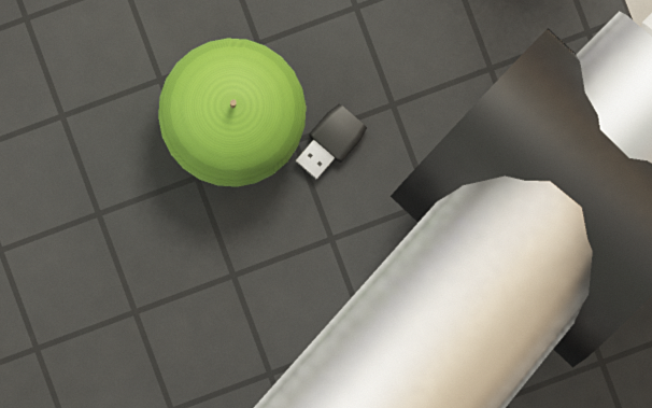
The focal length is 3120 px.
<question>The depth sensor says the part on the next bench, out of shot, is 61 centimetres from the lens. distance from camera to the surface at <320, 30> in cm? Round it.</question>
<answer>133 centimetres.</answer>
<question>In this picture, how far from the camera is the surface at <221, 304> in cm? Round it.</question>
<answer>132 centimetres.</answer>
